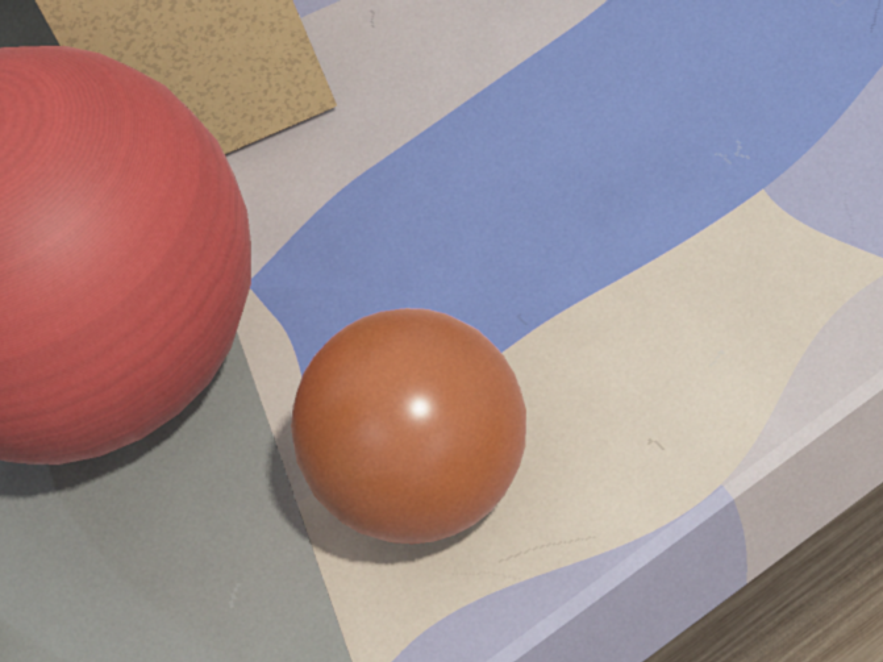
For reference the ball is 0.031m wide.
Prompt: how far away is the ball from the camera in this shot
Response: About 0.311m.

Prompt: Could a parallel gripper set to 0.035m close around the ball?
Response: Yes.

